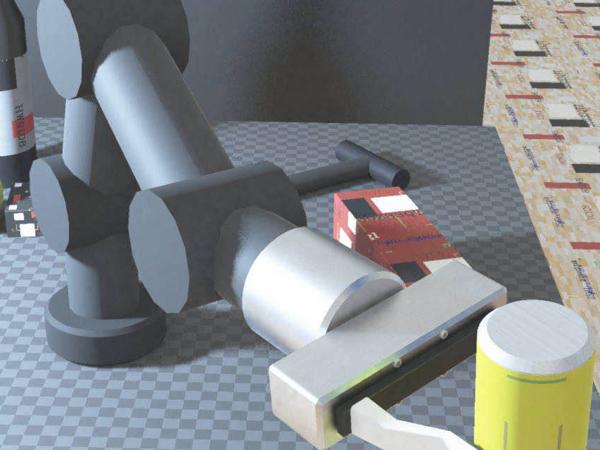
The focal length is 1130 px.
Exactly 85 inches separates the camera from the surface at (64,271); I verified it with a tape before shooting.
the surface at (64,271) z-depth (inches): 85
